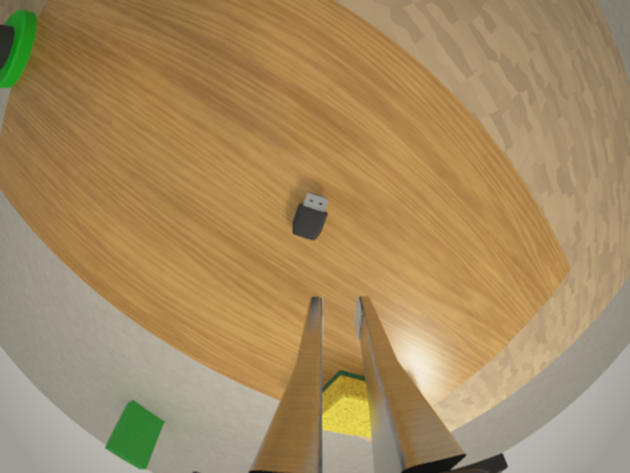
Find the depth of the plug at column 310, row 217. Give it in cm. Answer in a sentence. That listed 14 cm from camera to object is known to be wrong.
The plug at column 310, row 217 sits about 16.5 centimeters away.
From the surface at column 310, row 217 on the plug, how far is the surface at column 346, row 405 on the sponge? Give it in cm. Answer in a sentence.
I get 17.2 centimeters.
